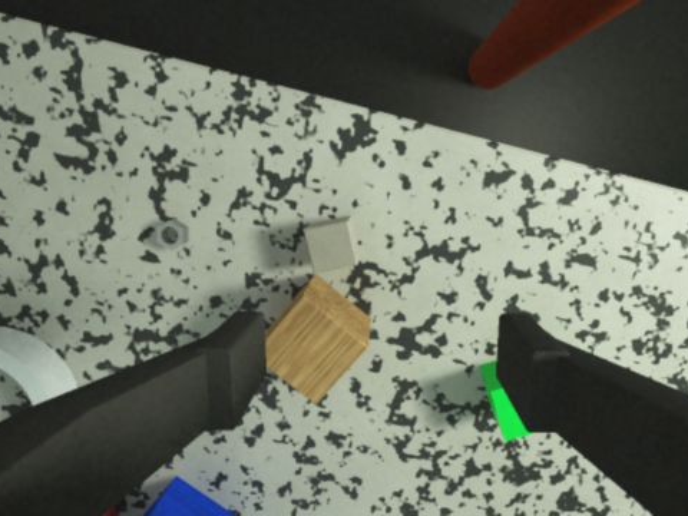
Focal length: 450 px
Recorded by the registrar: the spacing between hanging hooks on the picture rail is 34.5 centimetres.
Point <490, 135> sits 97.6 centimetres from the camera.
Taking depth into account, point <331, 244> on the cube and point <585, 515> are 27.3 centimetres apart.
